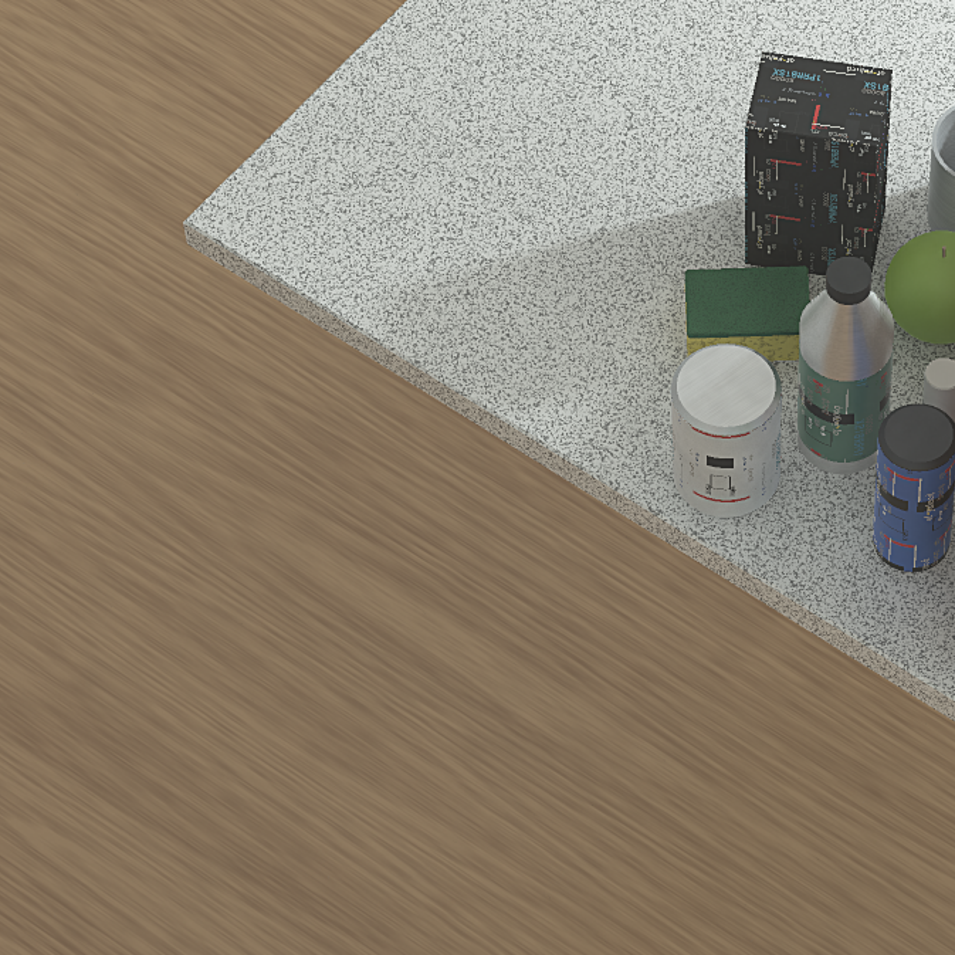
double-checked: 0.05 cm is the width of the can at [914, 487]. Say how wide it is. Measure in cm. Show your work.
0.05 cm can't be right, so I'll go by the picture.
Depth ≈ 260.3 cm
Edges: (875, 484), (954, 490)
Size in pixels = √((954 − 875)² + (490 − 484)²) = 79 px
Focal length ≈ 3950 px
True size = depth × size in pixels / focal length = 260.3 × 79 / 3950 = 5.2 cm
